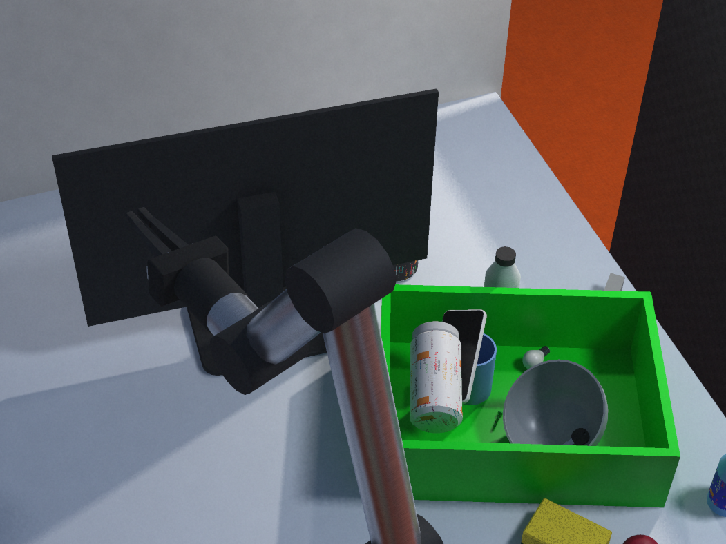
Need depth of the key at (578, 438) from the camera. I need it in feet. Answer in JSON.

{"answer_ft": 6}

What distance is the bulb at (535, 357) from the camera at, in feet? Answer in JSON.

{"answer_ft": 6.3}

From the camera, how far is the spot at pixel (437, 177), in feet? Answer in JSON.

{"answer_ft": 7.4}

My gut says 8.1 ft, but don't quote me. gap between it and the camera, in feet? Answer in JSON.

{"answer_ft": 7.4}

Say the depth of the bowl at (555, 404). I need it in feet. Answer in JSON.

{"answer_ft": 6.1}

